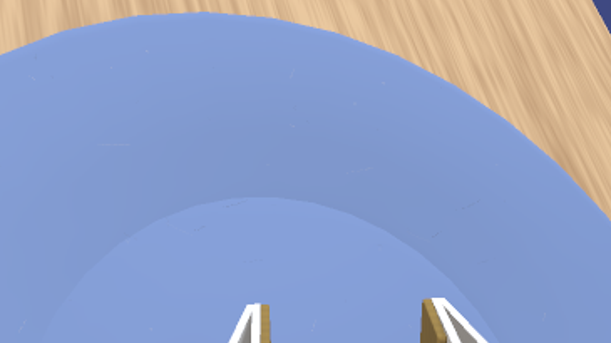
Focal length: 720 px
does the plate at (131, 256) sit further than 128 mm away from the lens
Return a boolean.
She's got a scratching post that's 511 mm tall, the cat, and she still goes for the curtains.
True.
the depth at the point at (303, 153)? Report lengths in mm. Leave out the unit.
221
